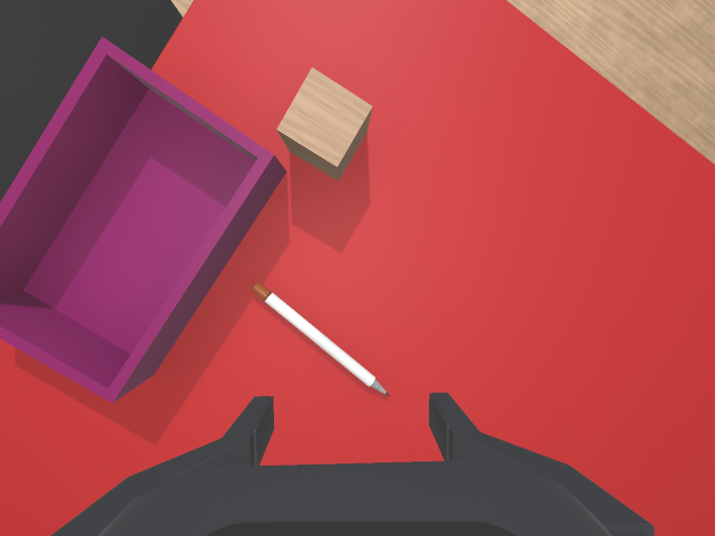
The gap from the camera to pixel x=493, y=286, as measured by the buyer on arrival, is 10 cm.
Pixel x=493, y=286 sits 10 cm from the camera.
